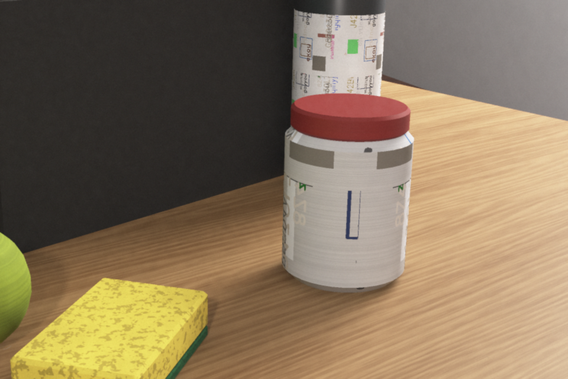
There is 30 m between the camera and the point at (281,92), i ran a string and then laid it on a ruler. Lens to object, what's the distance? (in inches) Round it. 30 m can't be right. It looks like about 30 in.
